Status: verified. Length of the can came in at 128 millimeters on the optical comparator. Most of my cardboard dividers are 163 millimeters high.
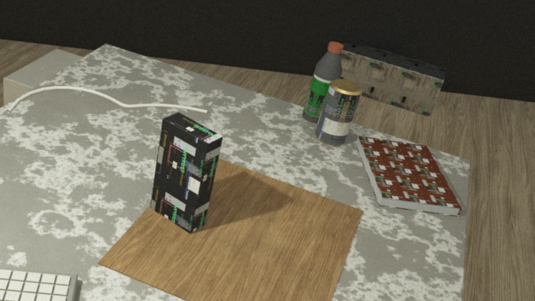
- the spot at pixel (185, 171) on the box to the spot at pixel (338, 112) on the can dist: 436 millimeters
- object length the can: 128 millimeters
